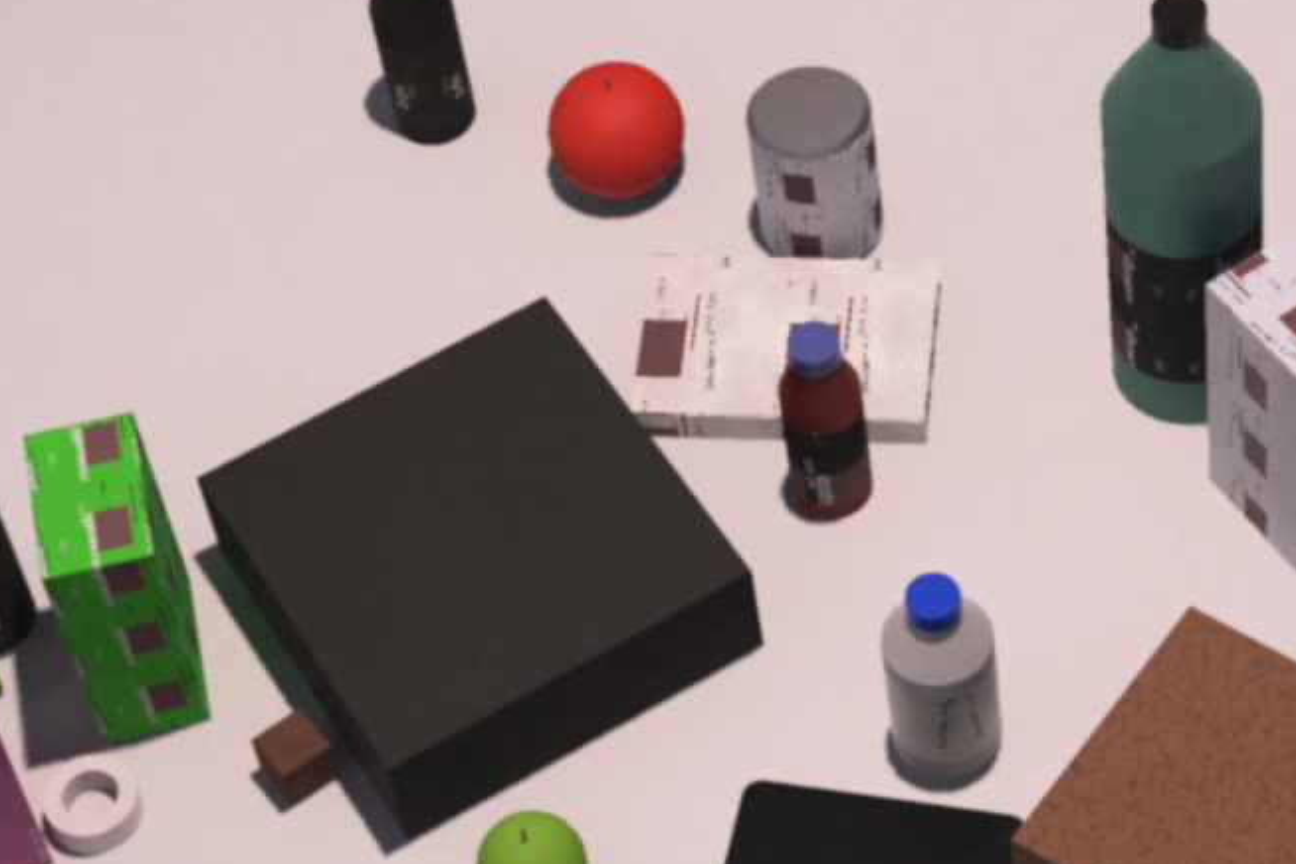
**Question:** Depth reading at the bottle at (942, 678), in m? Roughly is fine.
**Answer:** 2.3

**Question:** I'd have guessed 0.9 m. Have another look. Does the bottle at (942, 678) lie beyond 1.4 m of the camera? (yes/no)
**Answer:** Yes

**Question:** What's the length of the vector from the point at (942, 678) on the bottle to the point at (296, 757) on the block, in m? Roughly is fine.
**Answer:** 0.4

